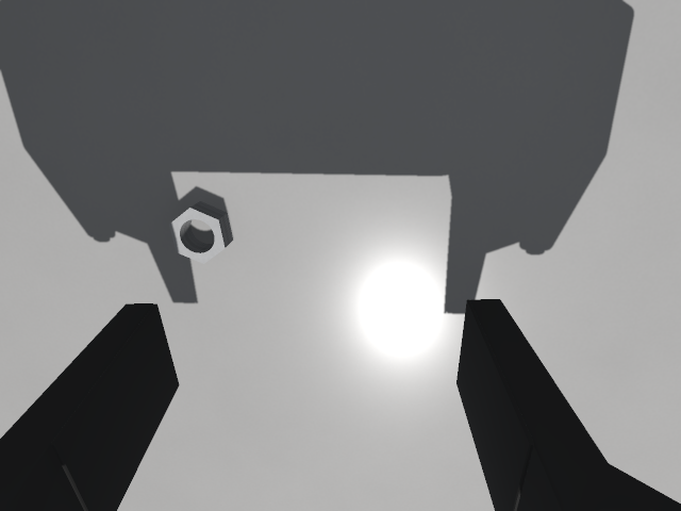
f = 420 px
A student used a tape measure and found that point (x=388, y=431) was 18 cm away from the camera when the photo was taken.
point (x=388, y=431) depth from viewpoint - 18 cm
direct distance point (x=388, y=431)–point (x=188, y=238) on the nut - 11.4 cm
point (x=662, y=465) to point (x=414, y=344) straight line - 11.7 cm
